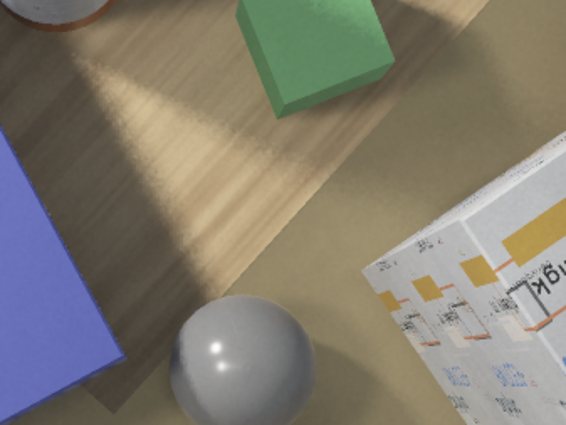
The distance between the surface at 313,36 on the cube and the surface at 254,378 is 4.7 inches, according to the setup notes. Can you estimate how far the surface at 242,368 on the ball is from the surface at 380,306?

3 inches.

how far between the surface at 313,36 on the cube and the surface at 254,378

4.7 inches.

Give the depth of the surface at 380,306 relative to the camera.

29.1 inches.

